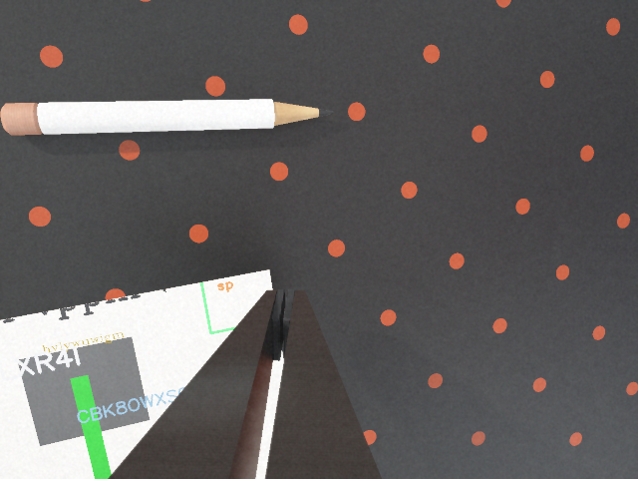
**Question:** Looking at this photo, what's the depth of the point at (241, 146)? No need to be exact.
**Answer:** 15 centimetres.

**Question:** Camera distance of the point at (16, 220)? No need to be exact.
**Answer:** 14 centimetres.

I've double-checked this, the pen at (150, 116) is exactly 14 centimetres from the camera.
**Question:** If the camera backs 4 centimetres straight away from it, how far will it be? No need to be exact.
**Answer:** 18 centimetres.

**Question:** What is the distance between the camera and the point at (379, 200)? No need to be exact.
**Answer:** 17 centimetres.

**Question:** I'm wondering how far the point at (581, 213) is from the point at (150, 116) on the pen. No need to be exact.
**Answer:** 16 centimetres.

